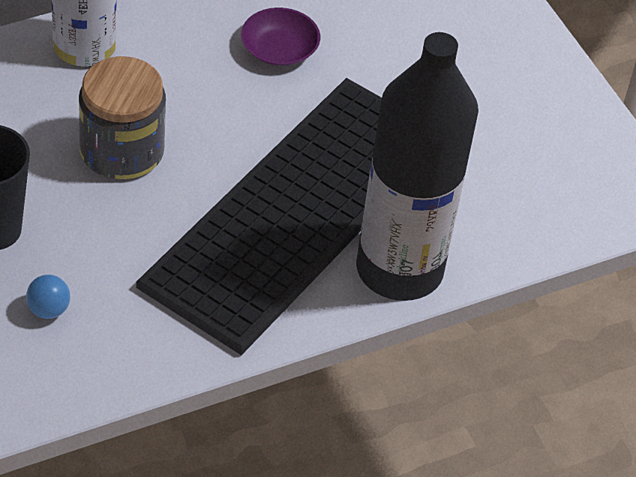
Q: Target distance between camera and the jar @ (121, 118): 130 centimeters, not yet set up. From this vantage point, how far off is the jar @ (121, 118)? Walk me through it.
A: Real size ≈ 12.4 cm
Opposite edges: (122, 56), (122, 178)
Size in the image = 178 − 56 = 122 px
Focal length ≈ 1990 px
Distance from the camera = focal length × real size ÷ size in the image = 1990 × 12.4 ÷ 122 = 202.3 cm
